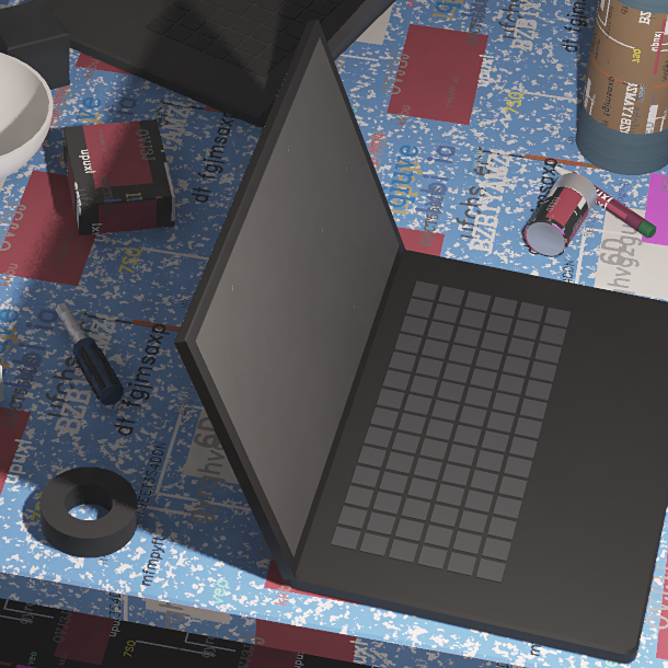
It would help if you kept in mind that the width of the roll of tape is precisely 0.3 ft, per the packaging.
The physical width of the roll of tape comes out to 0.3 ft.
